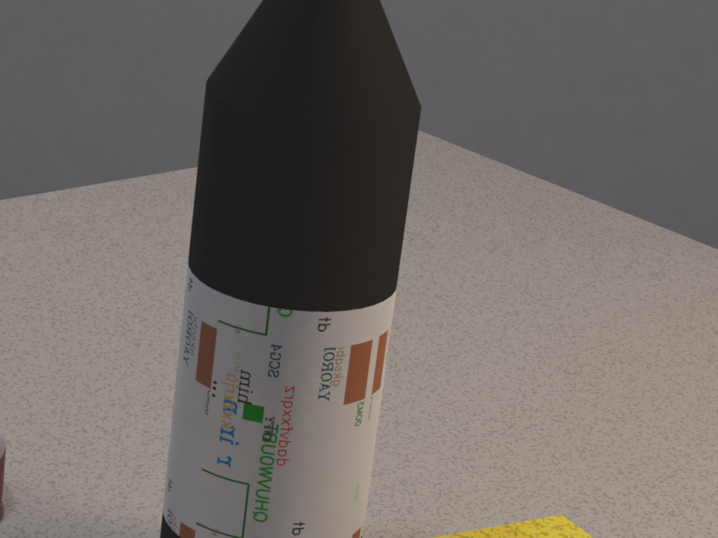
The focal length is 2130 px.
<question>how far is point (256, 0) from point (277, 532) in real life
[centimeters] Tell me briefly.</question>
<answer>Around 255 centimeters, point to point.</answer>
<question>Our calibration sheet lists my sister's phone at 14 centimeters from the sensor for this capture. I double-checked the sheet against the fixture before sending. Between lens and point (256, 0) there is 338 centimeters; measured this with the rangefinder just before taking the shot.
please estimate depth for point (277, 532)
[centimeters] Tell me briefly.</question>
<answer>89 centimeters from the camera.</answer>
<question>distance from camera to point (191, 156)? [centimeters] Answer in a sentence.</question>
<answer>It's 347 centimeters away.</answer>
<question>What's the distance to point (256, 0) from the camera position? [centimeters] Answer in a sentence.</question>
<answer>It's 338 centimeters, as stated.</answer>
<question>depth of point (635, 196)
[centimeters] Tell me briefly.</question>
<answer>Depth: 352 centimeters.</answer>
